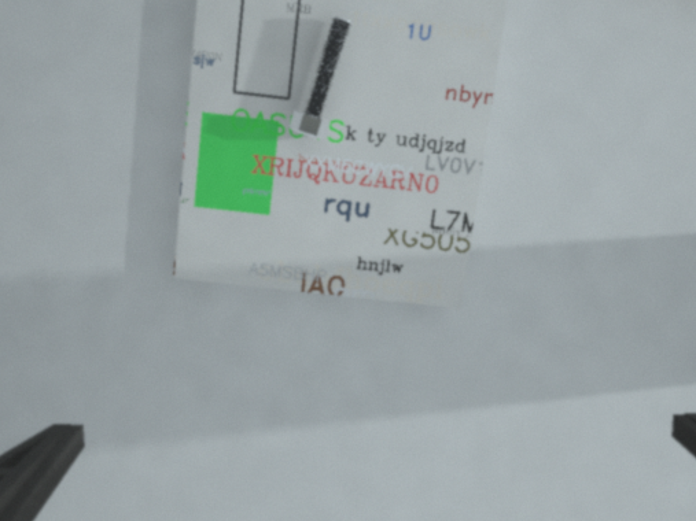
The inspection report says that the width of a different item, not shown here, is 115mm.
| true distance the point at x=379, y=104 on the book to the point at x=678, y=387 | 222mm. |
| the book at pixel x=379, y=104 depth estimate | 374mm. |
